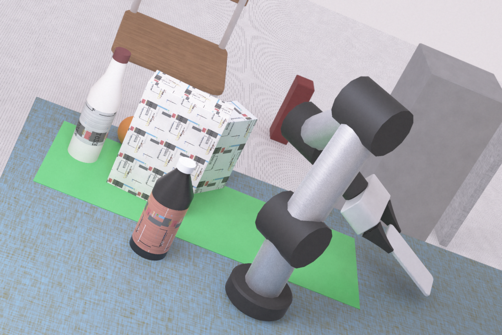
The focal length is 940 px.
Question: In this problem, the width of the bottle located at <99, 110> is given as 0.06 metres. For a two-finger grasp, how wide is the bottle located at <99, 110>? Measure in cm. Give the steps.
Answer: Physical span = 6.0 cm (given)
There's nothing to calculate: the width is 6.0 cm.
